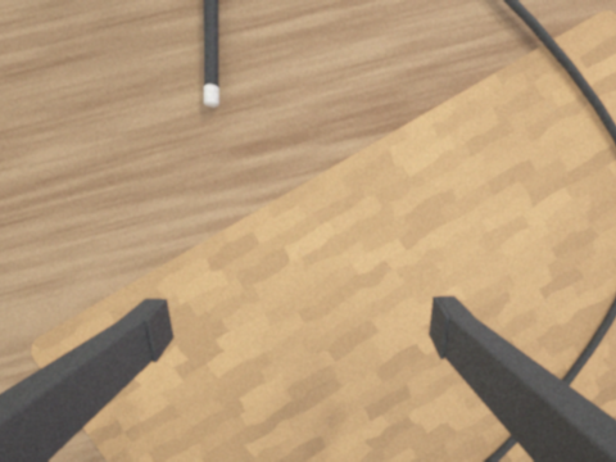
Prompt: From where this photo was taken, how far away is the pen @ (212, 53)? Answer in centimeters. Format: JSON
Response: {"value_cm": 18.1}

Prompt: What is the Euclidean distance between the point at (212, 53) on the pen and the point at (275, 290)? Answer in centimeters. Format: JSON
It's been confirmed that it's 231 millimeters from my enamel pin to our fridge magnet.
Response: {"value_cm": 13.4}

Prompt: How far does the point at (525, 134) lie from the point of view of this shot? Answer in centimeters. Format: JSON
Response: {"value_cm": 19}

